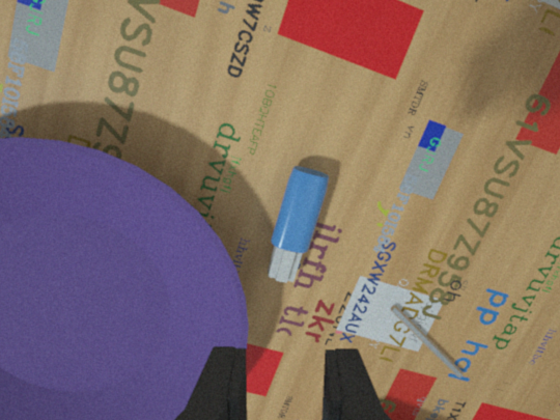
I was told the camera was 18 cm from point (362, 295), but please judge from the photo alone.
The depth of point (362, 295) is 22.9 cm.
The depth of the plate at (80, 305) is 21.6 cm.
